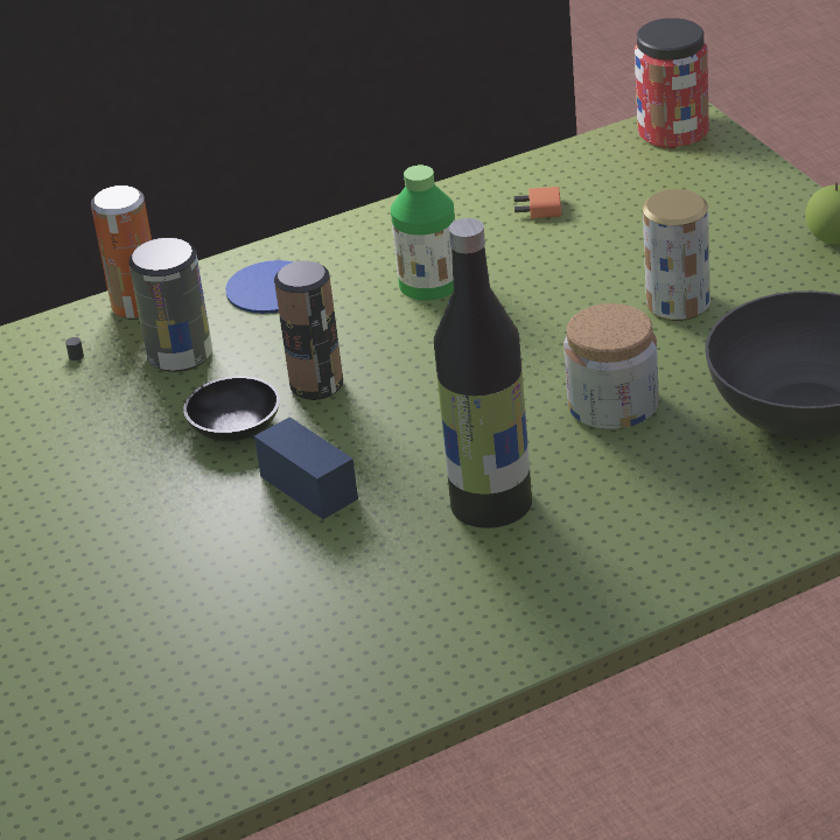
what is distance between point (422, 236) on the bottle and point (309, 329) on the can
20 cm

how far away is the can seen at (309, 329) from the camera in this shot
238 cm

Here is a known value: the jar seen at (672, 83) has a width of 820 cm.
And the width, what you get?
820 cm can't be right. It looks like about 8 cm.

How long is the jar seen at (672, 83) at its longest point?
14 cm

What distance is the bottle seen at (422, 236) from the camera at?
252 cm

